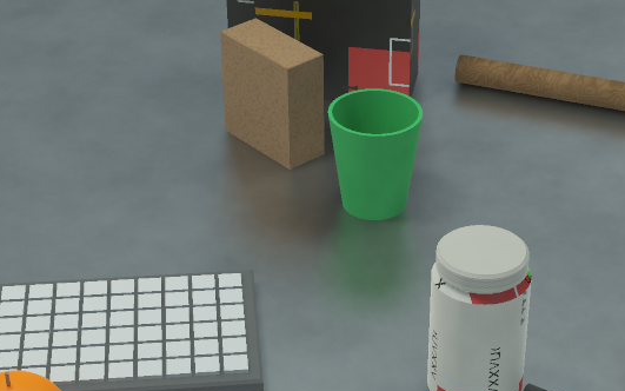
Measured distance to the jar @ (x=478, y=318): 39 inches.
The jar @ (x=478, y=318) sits 39 inches from the camera.
